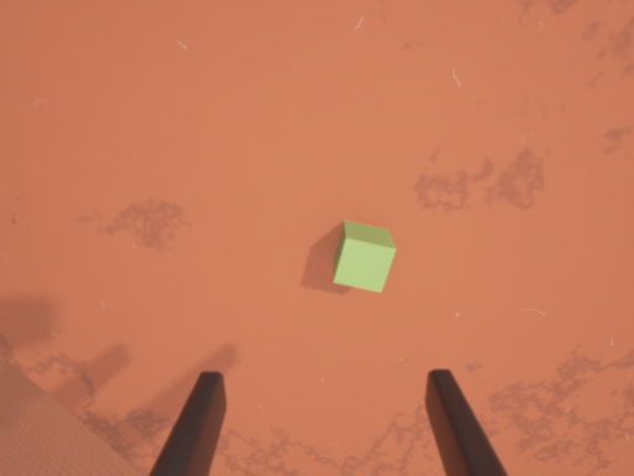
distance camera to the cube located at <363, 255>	20.9 cm.
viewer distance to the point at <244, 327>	26 cm.
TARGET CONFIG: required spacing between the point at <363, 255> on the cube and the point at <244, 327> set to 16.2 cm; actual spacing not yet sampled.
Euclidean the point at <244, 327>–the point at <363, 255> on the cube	10 cm.
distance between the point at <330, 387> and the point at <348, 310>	6.4 cm.
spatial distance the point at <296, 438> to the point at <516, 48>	28.5 cm.
